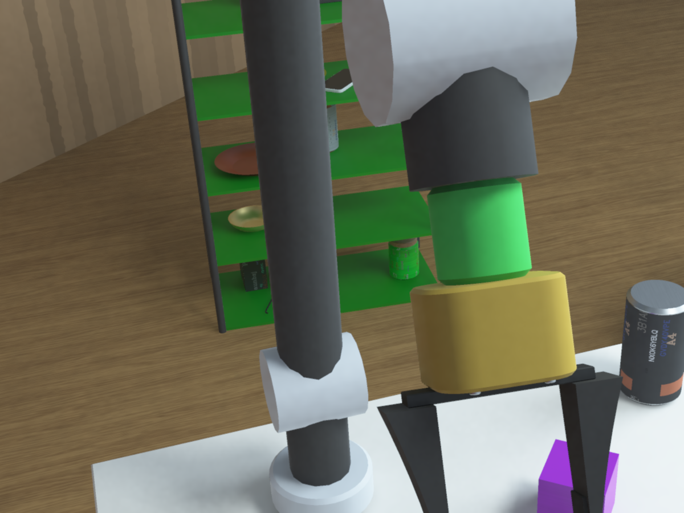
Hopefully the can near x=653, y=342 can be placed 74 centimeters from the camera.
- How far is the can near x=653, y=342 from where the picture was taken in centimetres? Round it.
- 103 centimeters
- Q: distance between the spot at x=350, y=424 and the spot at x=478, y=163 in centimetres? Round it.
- 69 centimeters
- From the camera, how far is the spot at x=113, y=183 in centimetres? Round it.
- 341 centimeters
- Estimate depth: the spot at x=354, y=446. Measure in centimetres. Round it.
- 98 centimeters
